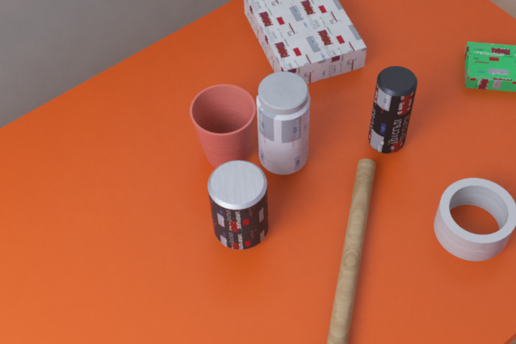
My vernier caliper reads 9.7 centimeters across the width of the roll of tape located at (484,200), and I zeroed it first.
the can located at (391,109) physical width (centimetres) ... 5.1
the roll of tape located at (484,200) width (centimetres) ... 9.7
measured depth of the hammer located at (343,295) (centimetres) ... 94.8
